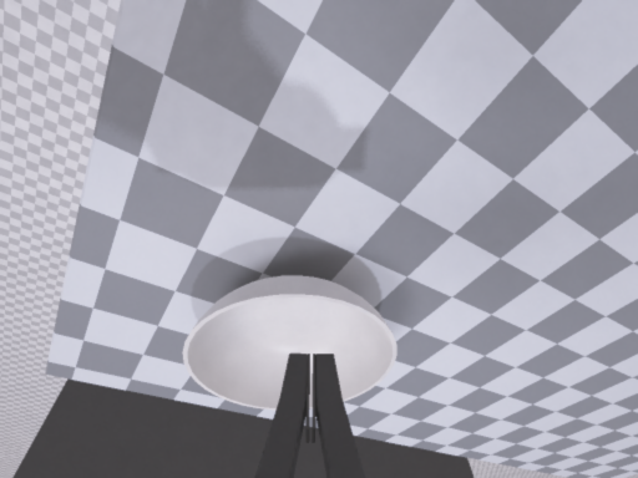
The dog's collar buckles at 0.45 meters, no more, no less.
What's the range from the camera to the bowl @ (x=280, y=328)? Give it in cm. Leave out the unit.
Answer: 28.9
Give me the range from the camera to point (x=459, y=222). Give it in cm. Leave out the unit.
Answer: 22.9
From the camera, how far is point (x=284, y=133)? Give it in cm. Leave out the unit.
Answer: 18.3
